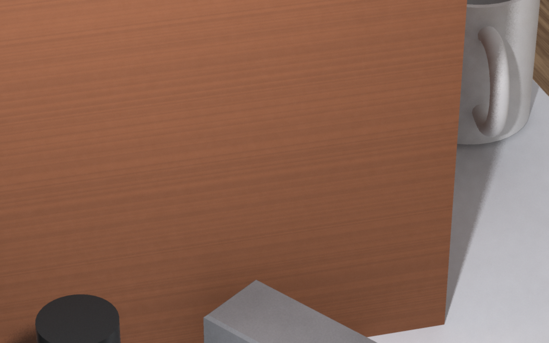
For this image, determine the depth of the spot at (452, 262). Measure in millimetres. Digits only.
916
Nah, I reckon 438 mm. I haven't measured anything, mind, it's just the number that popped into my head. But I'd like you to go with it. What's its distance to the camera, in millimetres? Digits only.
916
